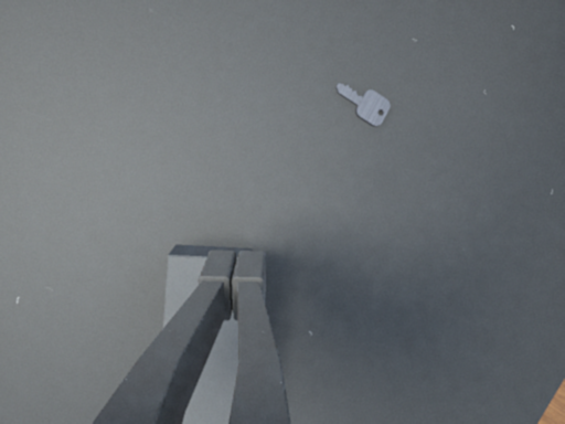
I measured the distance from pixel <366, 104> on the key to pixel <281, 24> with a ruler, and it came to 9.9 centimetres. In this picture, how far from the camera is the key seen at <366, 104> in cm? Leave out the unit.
33.3
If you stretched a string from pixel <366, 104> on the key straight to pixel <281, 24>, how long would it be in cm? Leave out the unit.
9.9
